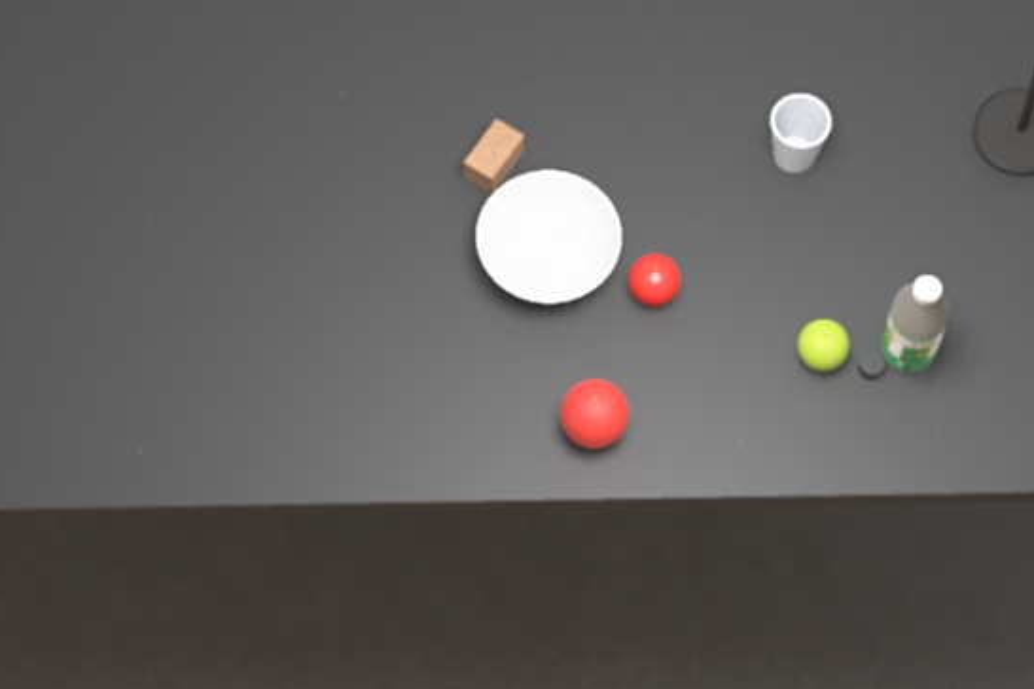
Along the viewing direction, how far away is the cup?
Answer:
Around 3.65 m.
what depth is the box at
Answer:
3.61 m from the camera.
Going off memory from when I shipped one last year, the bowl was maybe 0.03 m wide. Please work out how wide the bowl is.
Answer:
I'd estimate 0.17 m.
